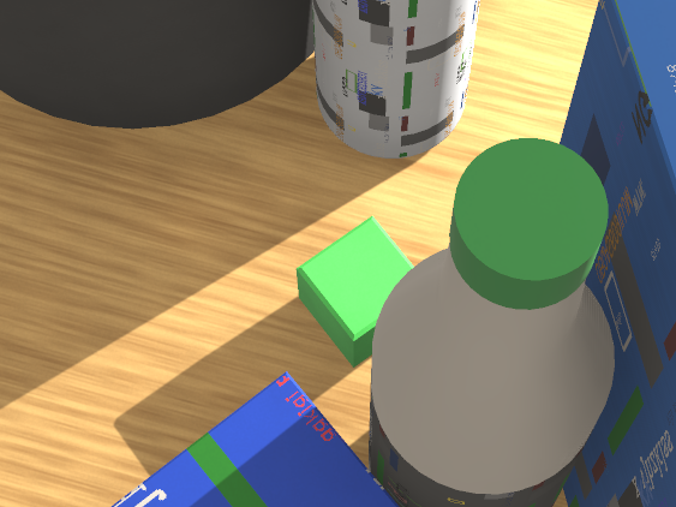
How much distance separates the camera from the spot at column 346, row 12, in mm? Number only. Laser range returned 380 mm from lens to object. 380
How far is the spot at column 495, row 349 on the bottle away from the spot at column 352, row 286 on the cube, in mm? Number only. 138
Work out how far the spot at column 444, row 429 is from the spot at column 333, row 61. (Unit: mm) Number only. 136
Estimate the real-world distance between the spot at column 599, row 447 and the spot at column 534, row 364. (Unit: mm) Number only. 83
